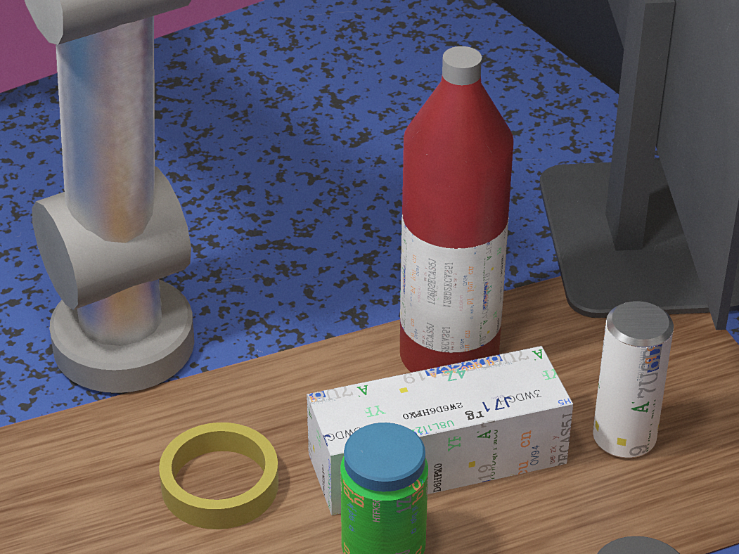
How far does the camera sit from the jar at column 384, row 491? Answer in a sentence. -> The jar at column 384, row 491 sits 1.34 metres from the camera.
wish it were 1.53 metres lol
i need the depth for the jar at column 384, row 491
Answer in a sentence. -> The jar at column 384, row 491 has a depth from the camera of 1.34 metres.
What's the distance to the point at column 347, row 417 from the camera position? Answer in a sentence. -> The camera sees the point at column 347, row 417 at a depth of 1.44 metres.
